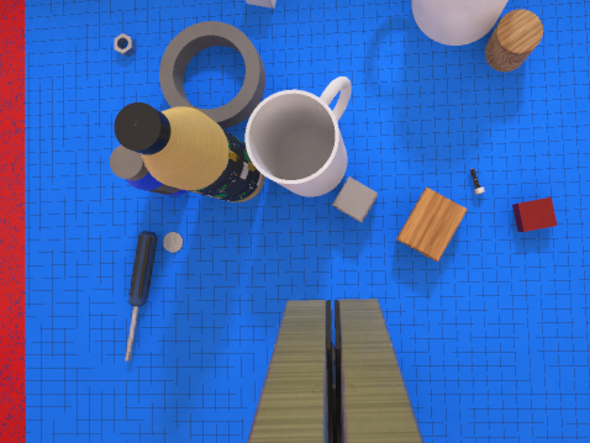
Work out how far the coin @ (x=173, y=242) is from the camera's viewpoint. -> Around 47.2 cm.
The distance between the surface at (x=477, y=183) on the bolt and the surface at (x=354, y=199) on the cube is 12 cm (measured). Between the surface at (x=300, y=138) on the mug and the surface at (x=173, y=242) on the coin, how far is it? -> I get 16.8 cm.
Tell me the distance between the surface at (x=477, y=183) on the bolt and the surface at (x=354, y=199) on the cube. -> I get 12 cm.
